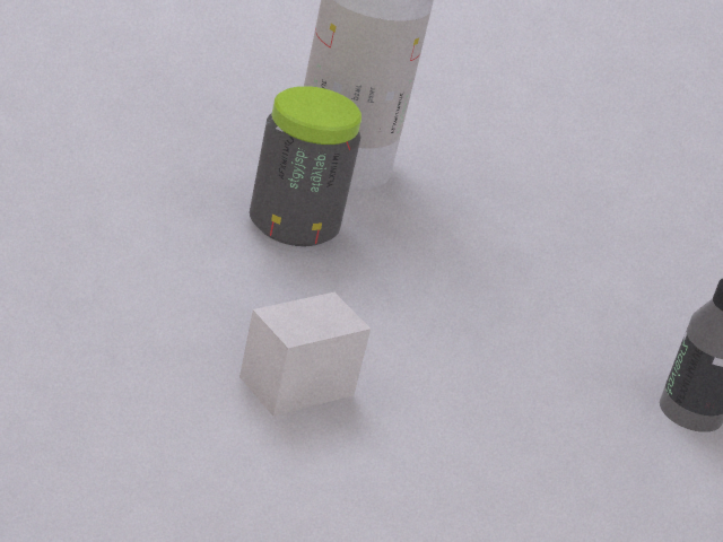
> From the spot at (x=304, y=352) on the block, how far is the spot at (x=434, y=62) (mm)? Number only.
601
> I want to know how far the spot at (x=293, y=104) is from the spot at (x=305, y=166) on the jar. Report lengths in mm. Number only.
49
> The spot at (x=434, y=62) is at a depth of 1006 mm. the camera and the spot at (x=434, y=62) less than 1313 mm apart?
yes
